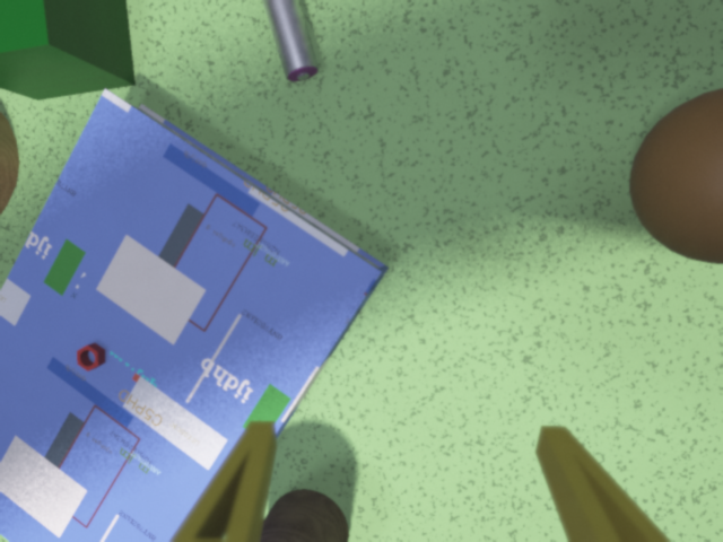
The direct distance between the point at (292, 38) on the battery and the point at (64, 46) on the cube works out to 0.083 m.
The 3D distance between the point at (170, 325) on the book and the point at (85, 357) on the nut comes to 0.04 m.
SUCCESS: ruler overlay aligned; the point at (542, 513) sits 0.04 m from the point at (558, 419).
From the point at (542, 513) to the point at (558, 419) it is 0.04 m.
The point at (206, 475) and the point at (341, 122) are 0.155 m apart.
